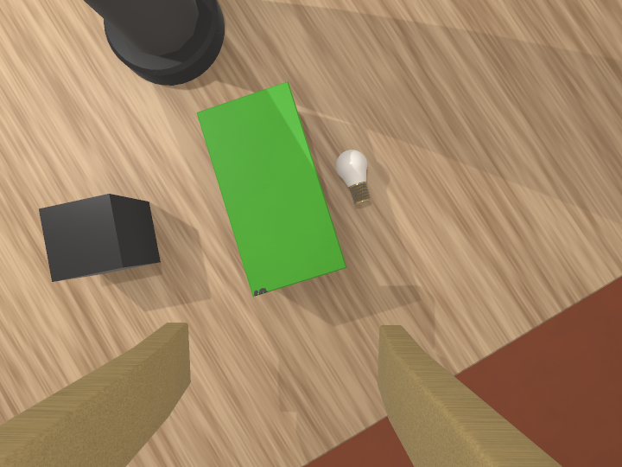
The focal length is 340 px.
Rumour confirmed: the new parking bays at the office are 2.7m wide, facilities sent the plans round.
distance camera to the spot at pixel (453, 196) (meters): 0.264
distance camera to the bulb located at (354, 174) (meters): 0.248
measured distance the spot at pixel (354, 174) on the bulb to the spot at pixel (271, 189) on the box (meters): 0.065
